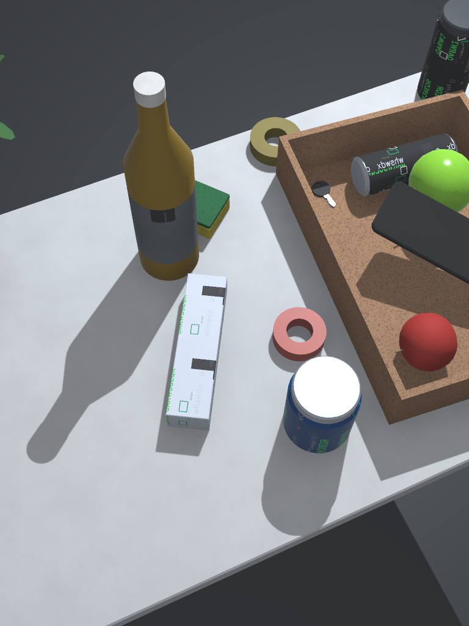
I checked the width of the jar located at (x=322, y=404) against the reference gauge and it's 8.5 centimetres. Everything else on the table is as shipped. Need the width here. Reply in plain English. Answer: From what you told me, 8.5 centimetres.
